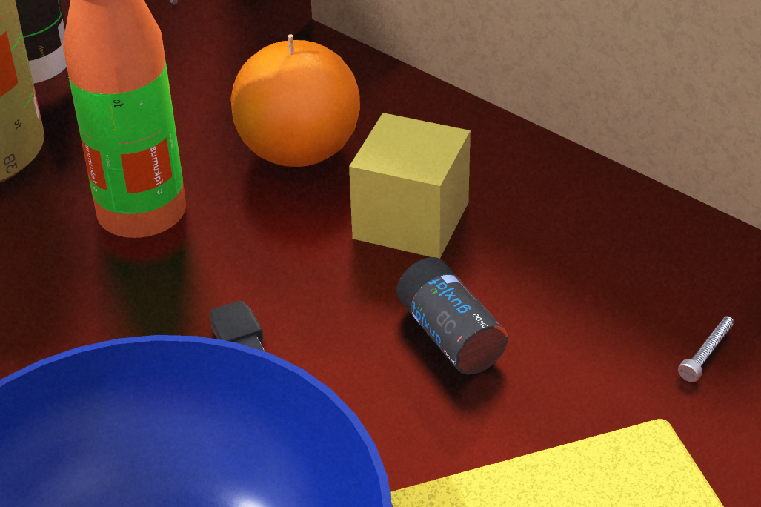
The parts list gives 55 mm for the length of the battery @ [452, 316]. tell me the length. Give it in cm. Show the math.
Physical size ≈ 5.5 cm (from the question)
Answer: 5.5 cm
